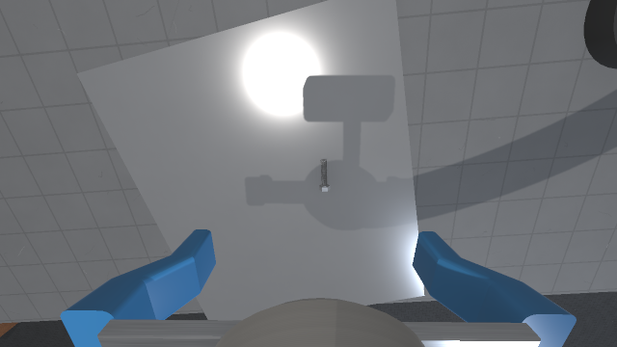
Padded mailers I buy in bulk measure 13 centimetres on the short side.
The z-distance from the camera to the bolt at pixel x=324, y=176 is 22 centimetres.
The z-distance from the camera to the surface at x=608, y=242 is 25 centimetres.
